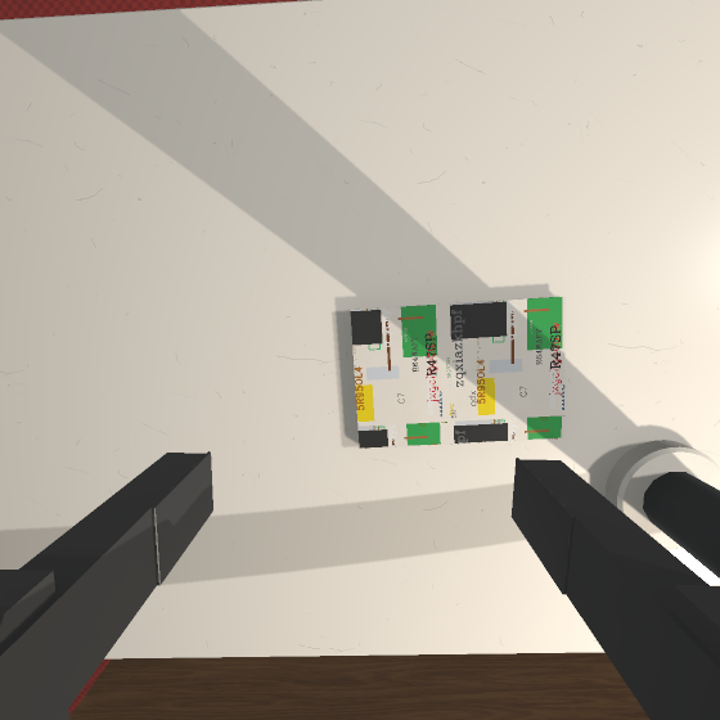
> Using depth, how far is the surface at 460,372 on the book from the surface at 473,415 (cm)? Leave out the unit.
3.8
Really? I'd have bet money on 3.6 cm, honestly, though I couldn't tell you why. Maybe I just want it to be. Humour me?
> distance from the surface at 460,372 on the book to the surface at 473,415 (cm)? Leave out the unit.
3.8
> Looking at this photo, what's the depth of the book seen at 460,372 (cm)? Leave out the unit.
33
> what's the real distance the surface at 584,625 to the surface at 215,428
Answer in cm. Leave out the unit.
38
